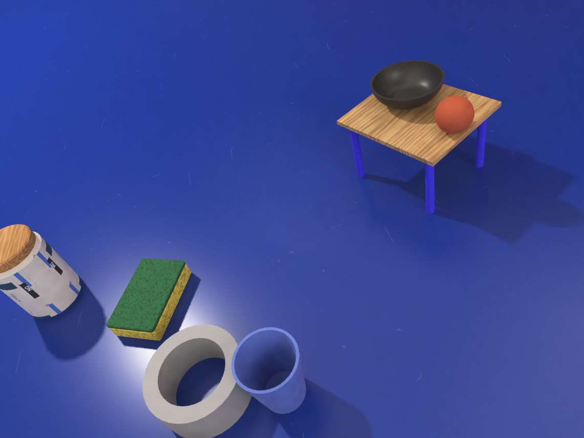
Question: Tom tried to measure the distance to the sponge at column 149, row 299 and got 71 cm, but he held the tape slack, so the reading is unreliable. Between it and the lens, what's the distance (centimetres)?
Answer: 59.9

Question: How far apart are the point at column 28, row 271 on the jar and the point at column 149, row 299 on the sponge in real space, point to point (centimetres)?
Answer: 15.8

